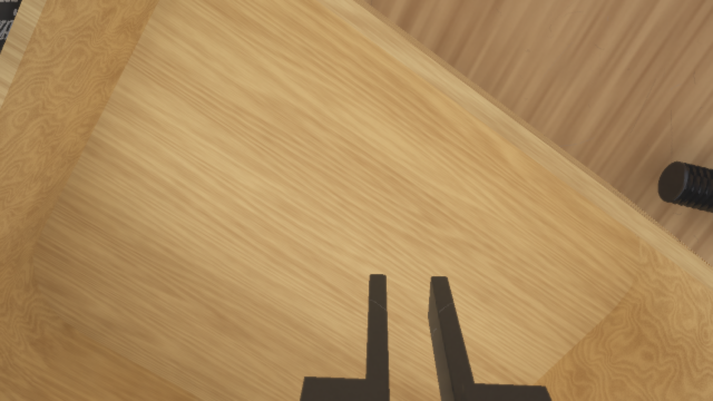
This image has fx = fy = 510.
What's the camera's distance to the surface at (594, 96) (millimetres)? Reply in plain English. The surface at (594, 96) is at a depth of 238 millimetres.
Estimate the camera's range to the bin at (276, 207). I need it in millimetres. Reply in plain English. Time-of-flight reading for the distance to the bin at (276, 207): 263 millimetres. The depth of the bin at (276, 207) is 263 millimetres.
